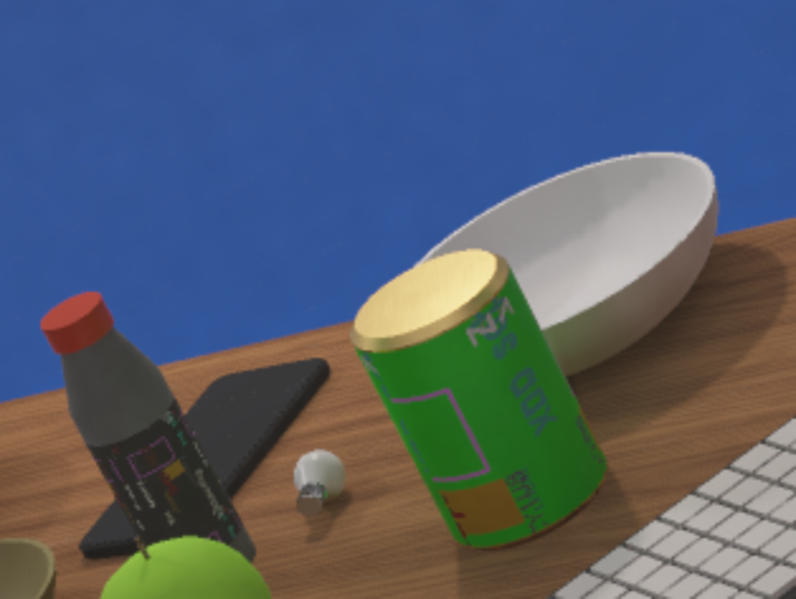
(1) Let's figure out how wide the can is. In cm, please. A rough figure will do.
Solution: Approximately 7 centimetres.
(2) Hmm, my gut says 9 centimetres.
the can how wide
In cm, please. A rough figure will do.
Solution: Just about 7 centimetres.
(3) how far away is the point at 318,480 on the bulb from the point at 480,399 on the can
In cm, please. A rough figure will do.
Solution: They're about 16 centimetres apart.
